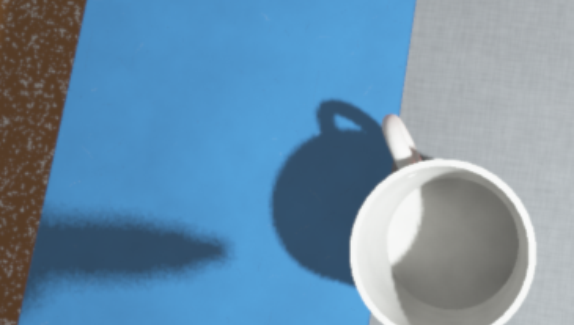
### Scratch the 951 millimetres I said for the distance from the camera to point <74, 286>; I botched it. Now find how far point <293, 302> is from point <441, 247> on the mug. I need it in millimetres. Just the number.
105

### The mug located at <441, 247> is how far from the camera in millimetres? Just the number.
392

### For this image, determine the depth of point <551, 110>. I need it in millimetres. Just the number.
381

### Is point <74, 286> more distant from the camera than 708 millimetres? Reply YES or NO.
NO.

